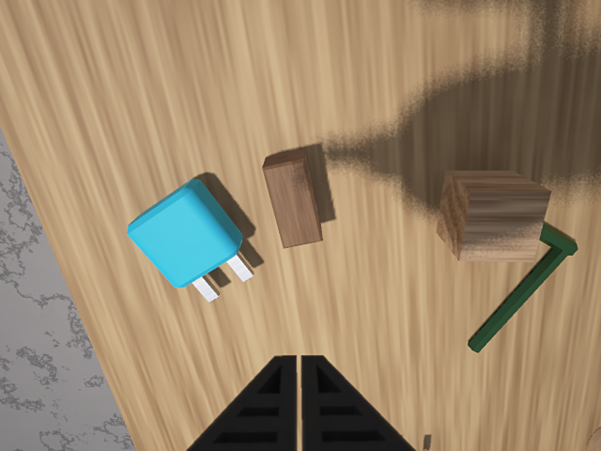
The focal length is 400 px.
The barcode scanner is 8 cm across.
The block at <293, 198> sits 18 cm from the camera.
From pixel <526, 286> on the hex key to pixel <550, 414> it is 11 cm.
